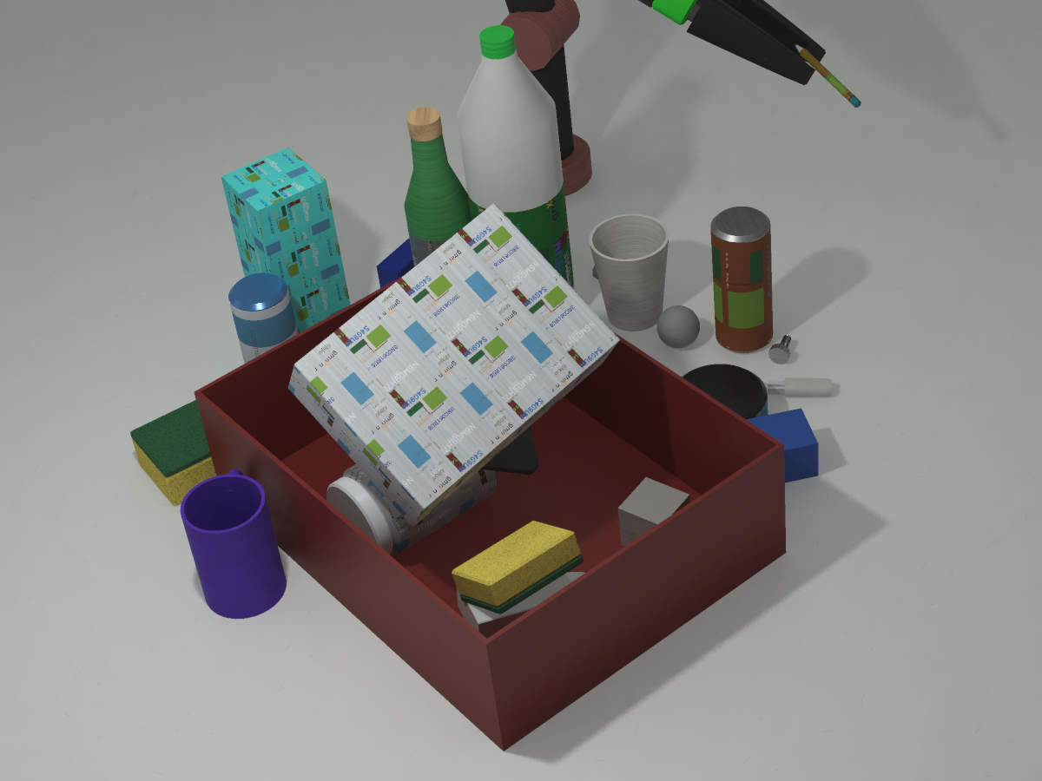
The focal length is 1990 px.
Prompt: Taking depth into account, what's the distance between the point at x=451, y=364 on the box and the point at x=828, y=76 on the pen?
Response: 52 cm

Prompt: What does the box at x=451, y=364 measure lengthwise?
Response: 22 cm

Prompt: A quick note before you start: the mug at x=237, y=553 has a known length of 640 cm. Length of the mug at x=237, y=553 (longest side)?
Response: I think there's been a mix-up: it looks like 12 cm, not 640 cm.

